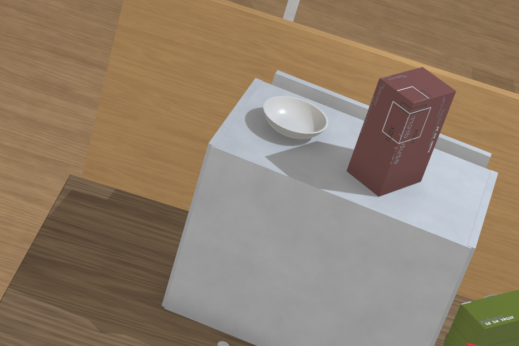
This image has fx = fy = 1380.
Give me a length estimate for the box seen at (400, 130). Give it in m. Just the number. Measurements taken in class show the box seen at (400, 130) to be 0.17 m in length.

0.17

